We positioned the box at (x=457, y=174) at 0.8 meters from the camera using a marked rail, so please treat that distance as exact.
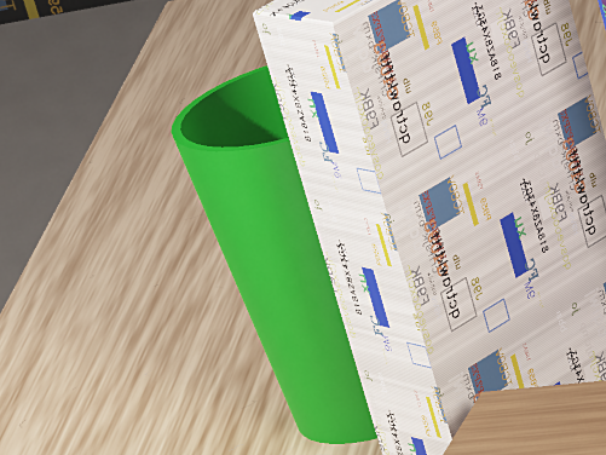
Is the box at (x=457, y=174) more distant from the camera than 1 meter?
Nope
